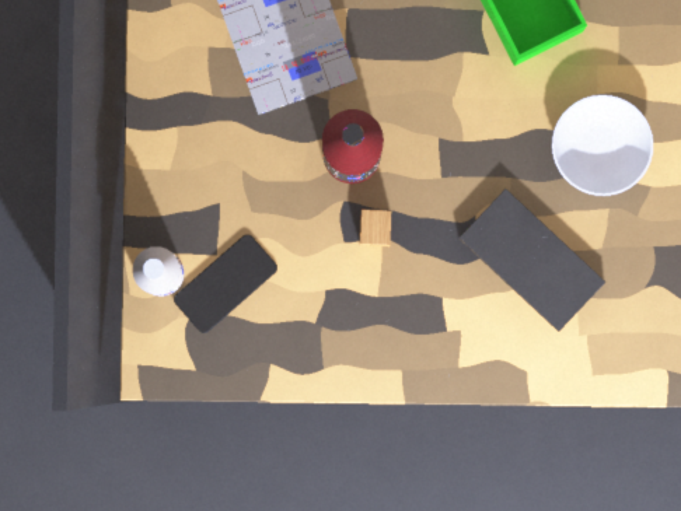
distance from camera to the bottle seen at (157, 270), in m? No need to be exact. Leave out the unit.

3.3

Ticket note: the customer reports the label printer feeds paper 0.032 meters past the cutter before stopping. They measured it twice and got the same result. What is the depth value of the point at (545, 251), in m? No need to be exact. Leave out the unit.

3.5

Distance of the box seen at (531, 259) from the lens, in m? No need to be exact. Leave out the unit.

3.5

